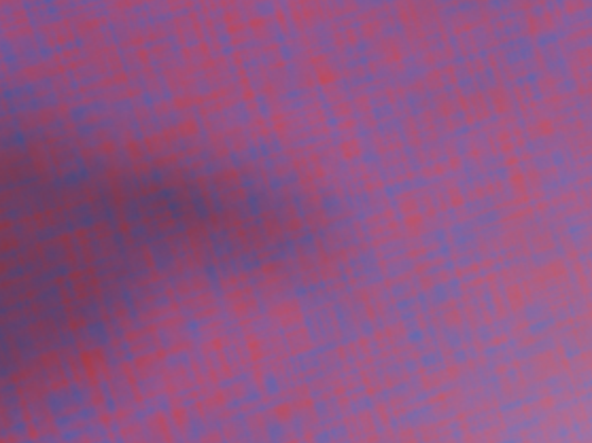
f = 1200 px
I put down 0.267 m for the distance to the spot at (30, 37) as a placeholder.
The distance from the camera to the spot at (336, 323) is 0.307 m.
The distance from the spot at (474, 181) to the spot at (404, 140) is 0.021 m.
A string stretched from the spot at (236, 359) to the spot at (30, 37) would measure 0.093 m.
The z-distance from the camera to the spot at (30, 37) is 0.309 m.
